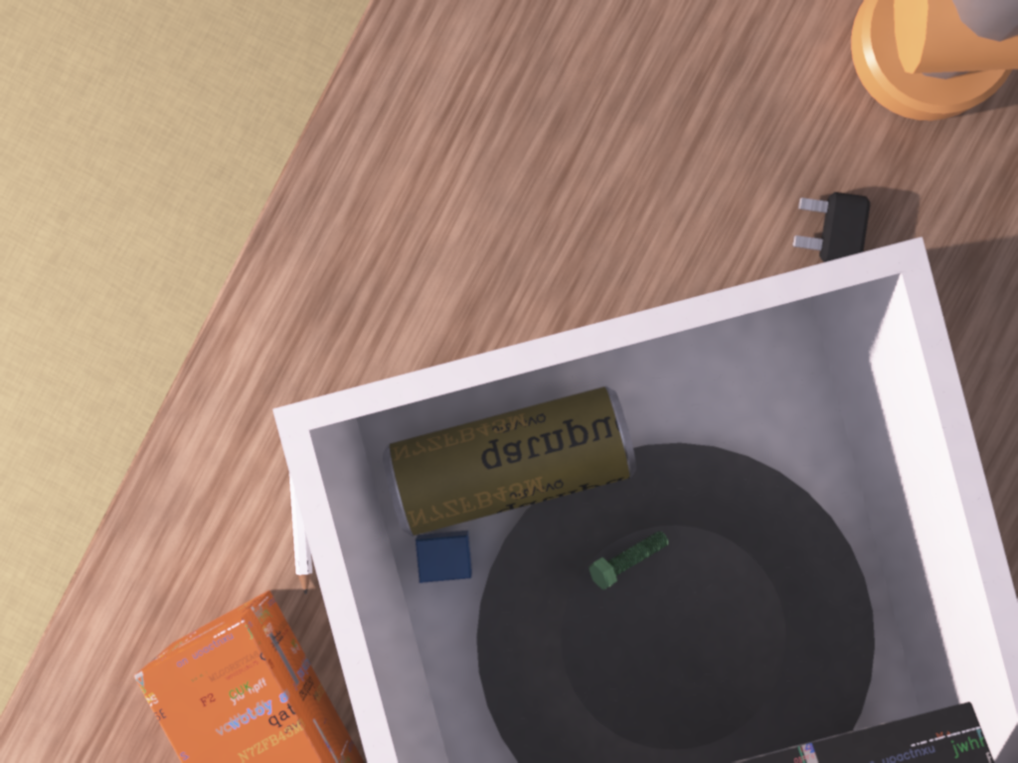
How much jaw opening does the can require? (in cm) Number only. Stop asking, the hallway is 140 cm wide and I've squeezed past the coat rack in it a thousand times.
5.1
